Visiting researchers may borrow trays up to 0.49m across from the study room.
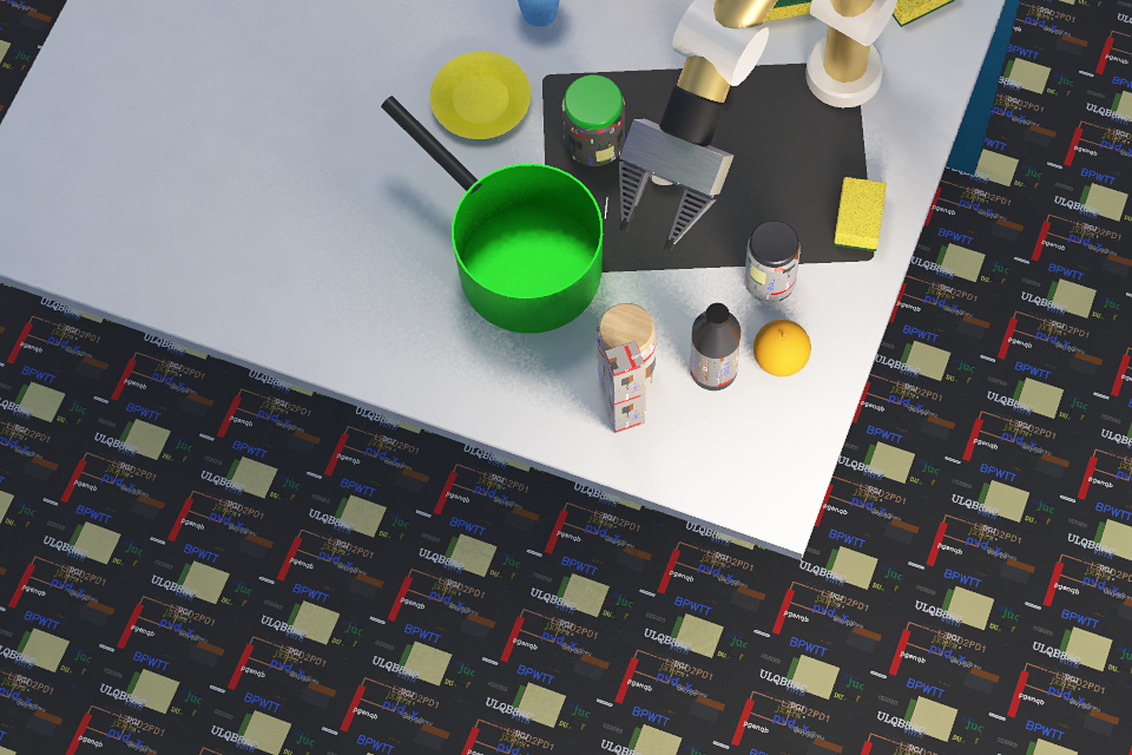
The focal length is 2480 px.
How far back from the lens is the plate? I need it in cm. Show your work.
Physical size ≈ 13.9 cm
Edges: (430, 95), (530, 95)
Apparent size = 530 - 430 = 100 px
Depth = focal length · physical size / apparent size = 2480 · 13.9 / 100 = 344.7 cm
